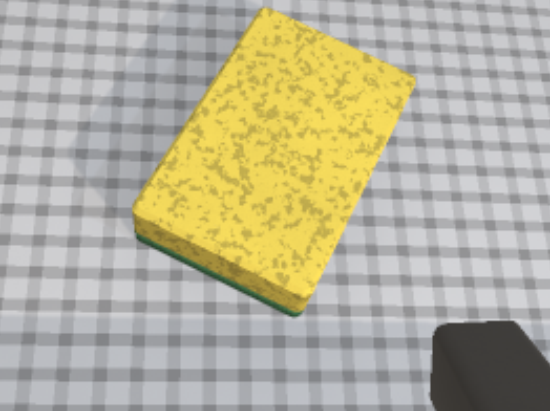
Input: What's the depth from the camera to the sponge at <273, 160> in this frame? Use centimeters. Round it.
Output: Approximately 27 cm.
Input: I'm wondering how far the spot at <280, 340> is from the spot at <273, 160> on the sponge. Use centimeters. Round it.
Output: Approximately 7 cm.
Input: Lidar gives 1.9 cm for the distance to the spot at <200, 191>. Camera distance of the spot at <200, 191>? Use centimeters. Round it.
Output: I think there's been a mix-up: it looks like 26 cm, not 1.9 cm.
